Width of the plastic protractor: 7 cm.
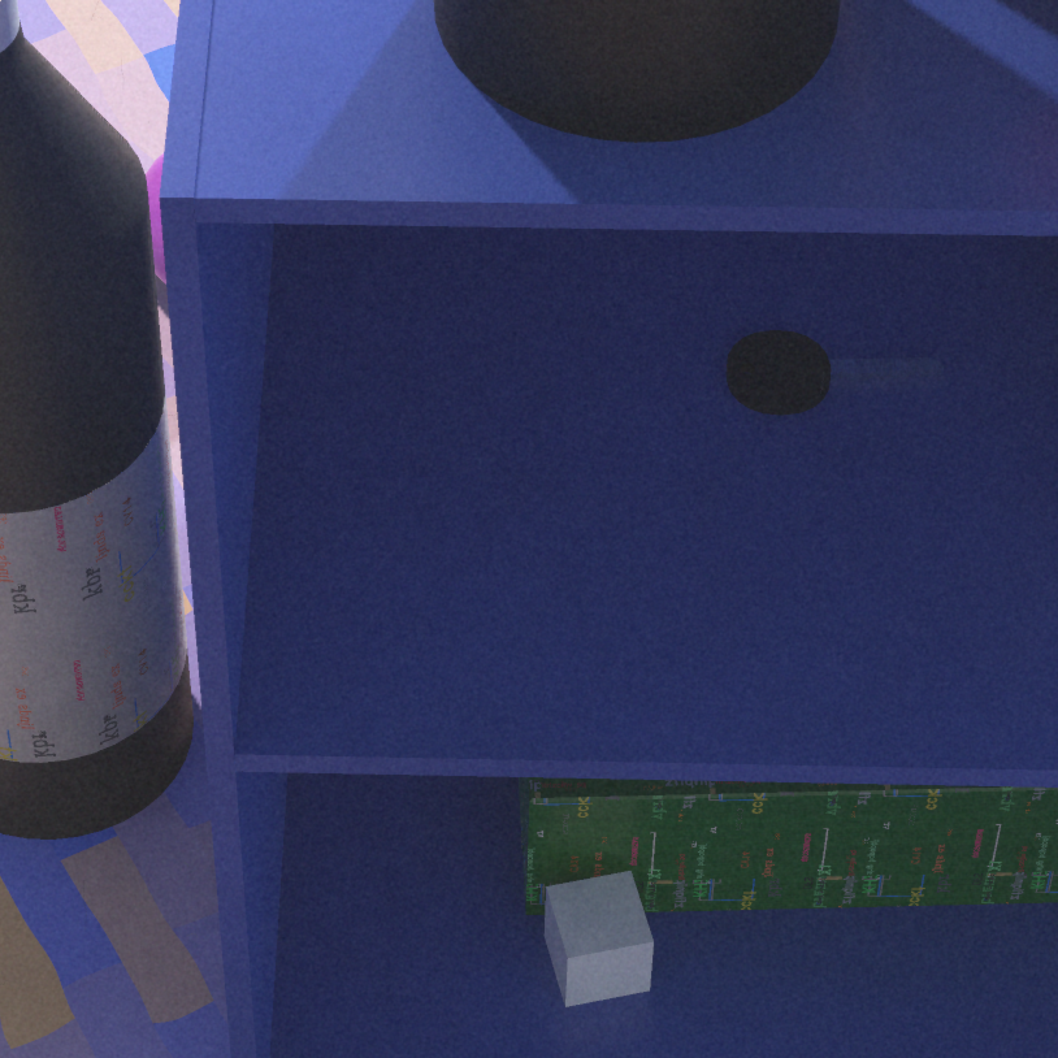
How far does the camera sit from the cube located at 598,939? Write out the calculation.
True size ~ 3.1 cm
Opposite edges: (548, 948), (649, 928)
Size in the image = sqrt((649 - 548)**2 + (948 - 928)**2) = 103 px
Focal length ~ 3590 px
Depth = focal length * true size / size in the image = 3590 * 3.1 / 103 = 108.0 cm
